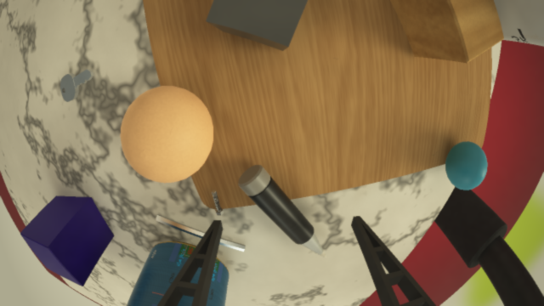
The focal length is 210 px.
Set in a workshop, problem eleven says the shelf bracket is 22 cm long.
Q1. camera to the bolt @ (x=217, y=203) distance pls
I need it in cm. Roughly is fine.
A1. The camera is 12 cm from the bolt @ (x=217, y=203).

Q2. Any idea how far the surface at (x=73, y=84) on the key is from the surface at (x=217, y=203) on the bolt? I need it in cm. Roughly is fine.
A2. Estimated: 13 cm.

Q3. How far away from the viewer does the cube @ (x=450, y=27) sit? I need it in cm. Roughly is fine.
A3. About 5 cm.

